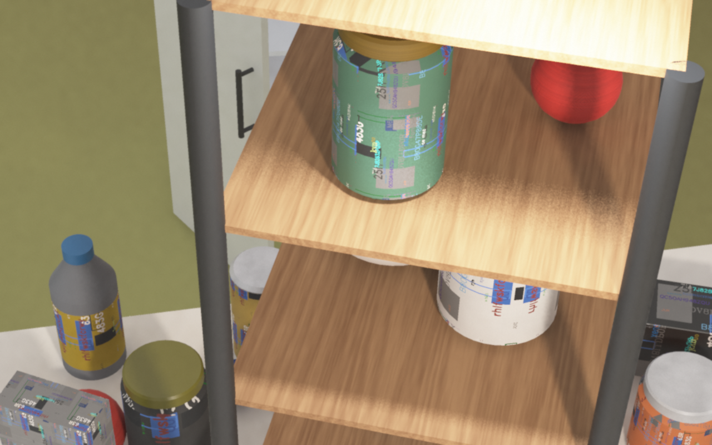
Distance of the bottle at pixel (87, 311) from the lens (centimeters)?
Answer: Its depth is about 136.8 cm.
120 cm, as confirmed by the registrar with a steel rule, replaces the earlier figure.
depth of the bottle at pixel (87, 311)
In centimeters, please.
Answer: 120 cm, going by the figure you gave.
